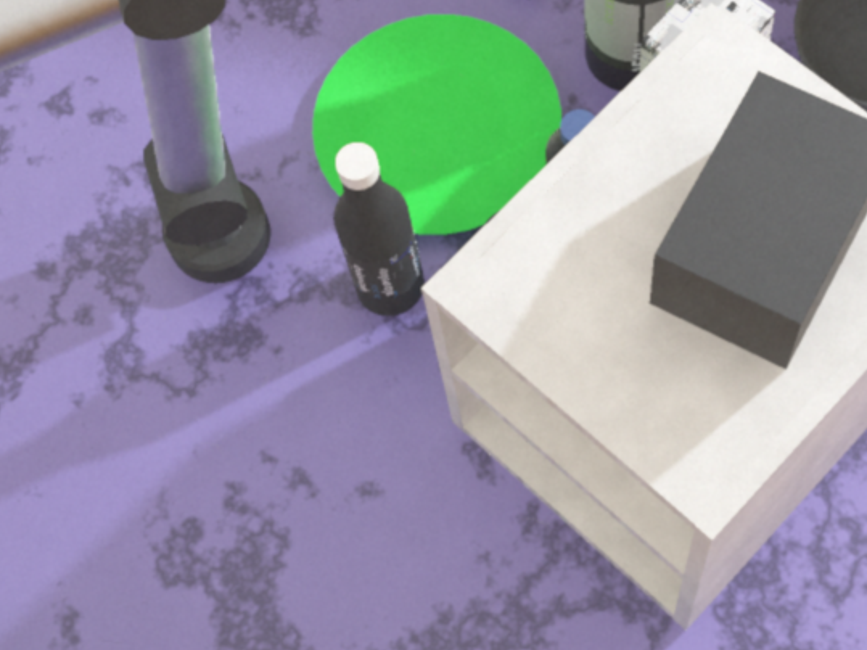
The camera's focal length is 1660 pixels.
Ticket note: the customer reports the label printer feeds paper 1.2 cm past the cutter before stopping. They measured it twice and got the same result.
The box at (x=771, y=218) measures 10.2 cm across.
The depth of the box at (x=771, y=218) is 103.3 cm.
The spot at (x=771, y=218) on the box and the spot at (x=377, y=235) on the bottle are 36 cm apart.
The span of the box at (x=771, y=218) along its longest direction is 16.7 cm.
